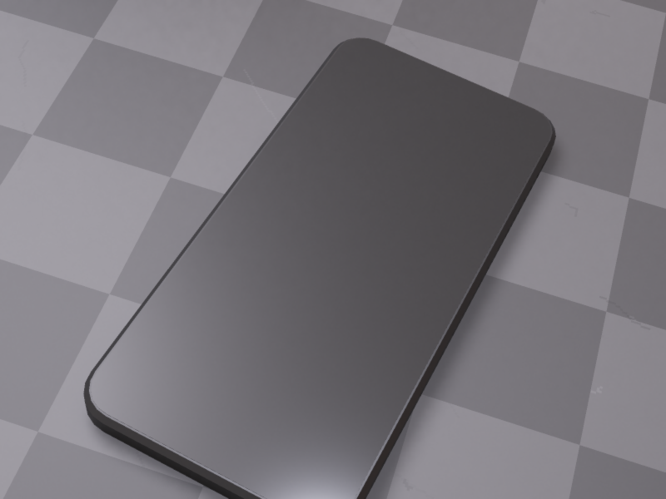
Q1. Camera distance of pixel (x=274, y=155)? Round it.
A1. 0.34 metres

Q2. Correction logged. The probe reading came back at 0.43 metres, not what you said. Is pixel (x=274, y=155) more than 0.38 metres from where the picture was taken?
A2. Yep

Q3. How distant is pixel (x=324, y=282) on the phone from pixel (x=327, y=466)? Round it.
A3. 0.07 metres

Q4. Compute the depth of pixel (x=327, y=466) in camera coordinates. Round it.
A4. 0.36 metres

